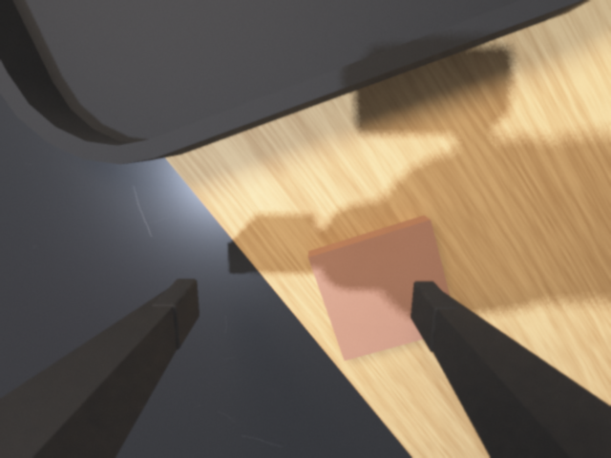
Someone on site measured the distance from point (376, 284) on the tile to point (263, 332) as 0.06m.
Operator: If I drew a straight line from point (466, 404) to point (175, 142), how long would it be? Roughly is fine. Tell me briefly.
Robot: 0.12m
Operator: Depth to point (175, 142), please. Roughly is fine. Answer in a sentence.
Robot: That's 0.12m.
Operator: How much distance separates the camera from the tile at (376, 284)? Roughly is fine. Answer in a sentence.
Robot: The depth is 0.15m.
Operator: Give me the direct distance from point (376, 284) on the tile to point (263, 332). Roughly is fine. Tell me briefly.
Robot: Using the given value, 0.06m.
